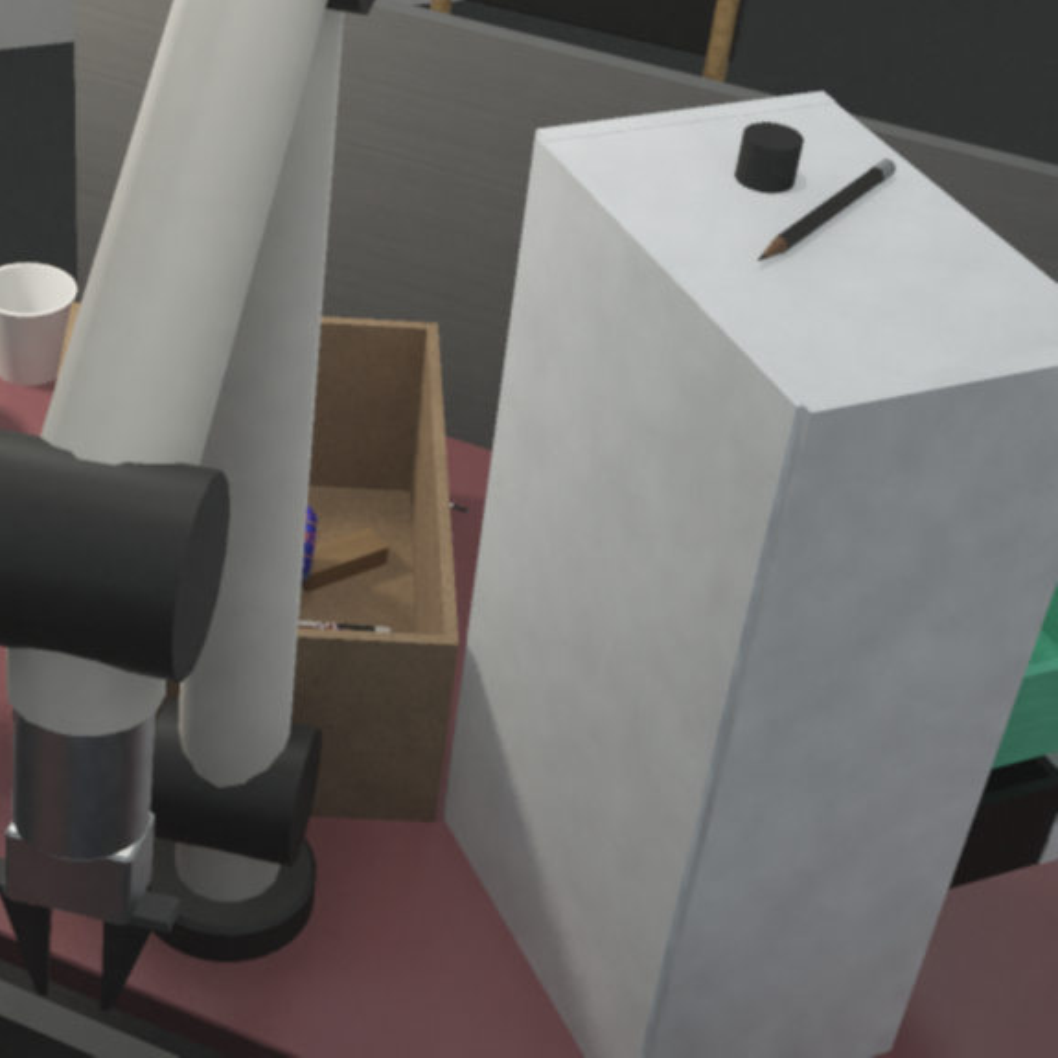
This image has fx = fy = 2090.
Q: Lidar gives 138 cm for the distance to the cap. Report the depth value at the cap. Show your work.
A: Depth = 138.0 cm, as given
So the depth is 138.0 cm.
